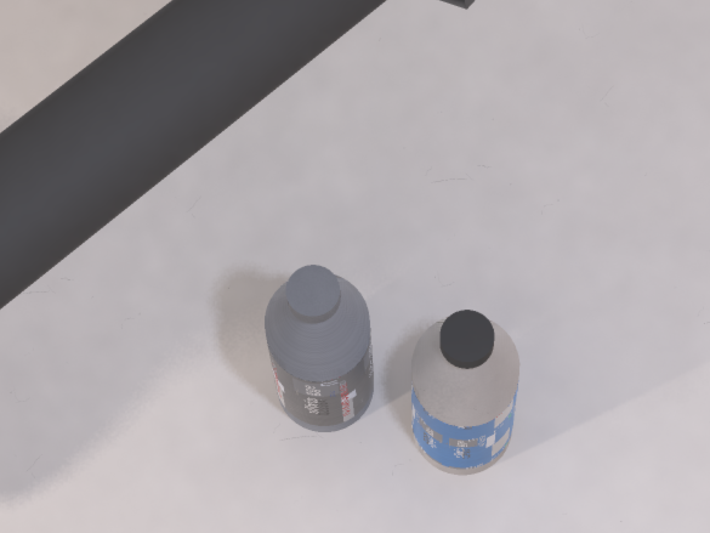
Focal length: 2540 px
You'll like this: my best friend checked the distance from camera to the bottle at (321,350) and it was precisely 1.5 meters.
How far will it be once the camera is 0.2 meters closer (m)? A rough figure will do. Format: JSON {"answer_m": 1.3}
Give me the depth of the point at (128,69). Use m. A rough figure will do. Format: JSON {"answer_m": 1.4}
